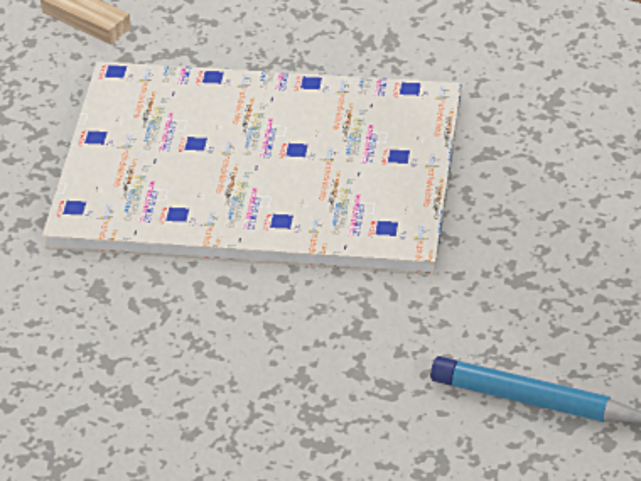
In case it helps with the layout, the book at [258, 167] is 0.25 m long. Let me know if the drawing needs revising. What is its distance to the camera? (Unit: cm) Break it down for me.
Physical size: about 25.0 cm (as stated)
Endpoints: (68, 153), (447, 179)
Apparent size = sqrt((447 - 68)^2 + (179 - 153)^2) = 380 px
Focal length: about 2370 px
Depth = focal length * physical size / apparent size = 2370 * 25.0 / 380 = 155.9 cm
